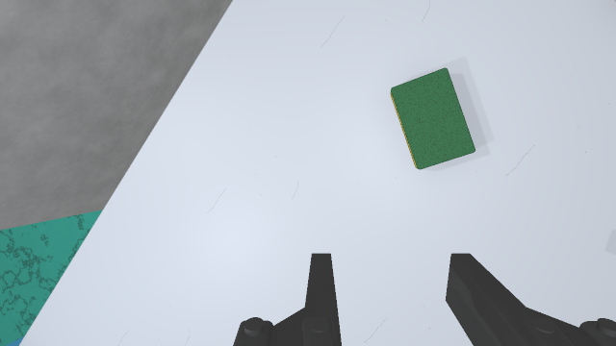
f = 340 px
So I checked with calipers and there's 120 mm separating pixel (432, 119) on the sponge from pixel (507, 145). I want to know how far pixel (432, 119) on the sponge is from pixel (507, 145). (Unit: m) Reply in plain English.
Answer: Pixel (432, 119) on the sponge and pixel (507, 145) are 0.12 m apart.
